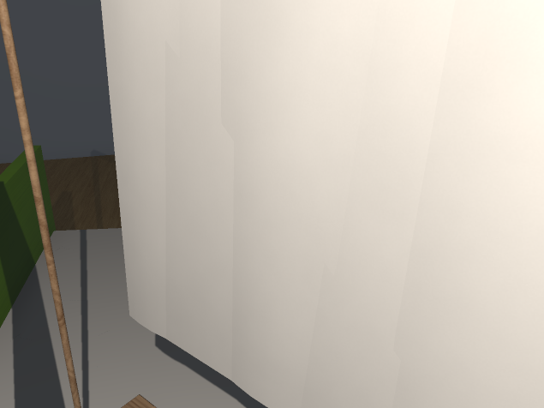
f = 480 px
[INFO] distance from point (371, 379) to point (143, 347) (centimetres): 50.3
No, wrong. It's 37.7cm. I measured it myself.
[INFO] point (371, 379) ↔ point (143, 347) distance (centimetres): 37.7
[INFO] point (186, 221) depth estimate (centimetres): 19.4
